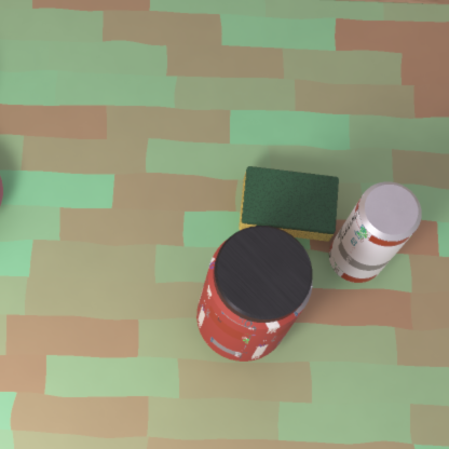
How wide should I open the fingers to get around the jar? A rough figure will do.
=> Something like 8 cm.
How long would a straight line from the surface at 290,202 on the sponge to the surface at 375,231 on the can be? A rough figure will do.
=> It's about 13 cm.
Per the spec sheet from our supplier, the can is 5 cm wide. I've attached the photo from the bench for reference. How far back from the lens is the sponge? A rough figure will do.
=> It's 94 cm away.
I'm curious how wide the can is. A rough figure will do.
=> 5 cm wide.
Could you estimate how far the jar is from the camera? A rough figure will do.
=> The camera is 79 cm from the jar.
